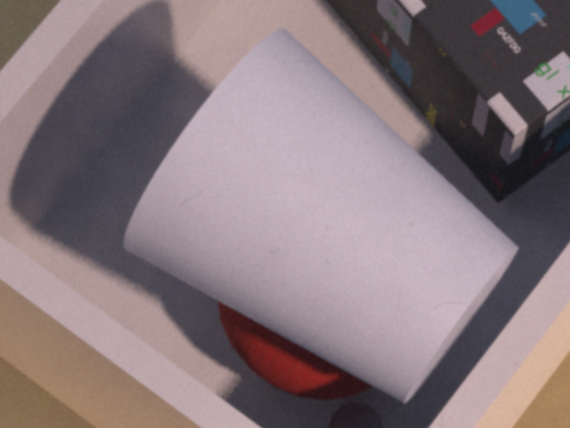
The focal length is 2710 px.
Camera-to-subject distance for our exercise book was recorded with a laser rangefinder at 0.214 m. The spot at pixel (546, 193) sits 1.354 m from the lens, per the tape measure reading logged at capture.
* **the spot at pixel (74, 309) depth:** 1.171 m
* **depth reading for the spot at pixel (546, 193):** 1.354 m
